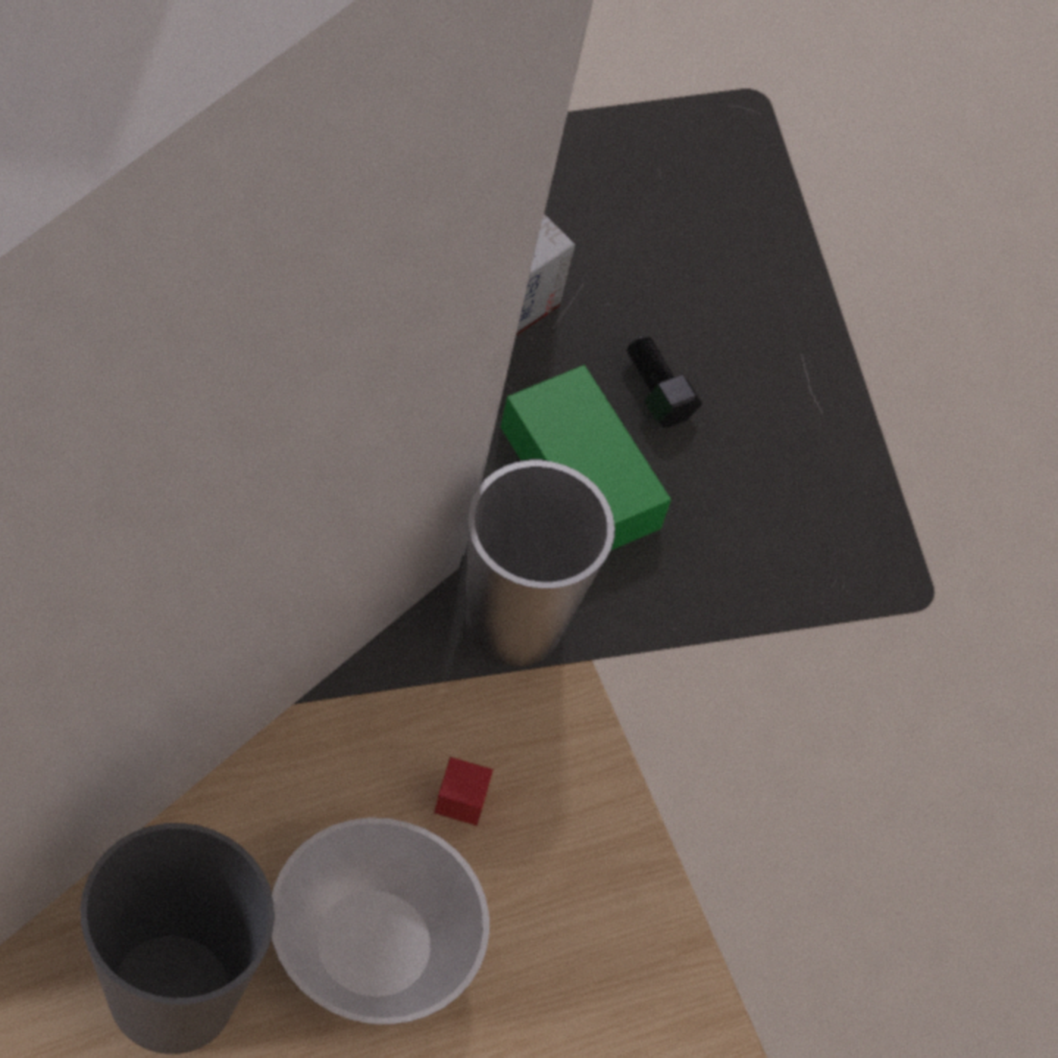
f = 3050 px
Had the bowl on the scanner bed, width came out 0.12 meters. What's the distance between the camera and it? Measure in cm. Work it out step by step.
True size = 12.0 cm (as stated)
Endpoints: (275, 921), (488, 921)
Size in pixels = 488 - 275 = 213 px
Depth = focal length * true size / size in pixels = 3050 * 12.0 / 213 = 171.8 cm
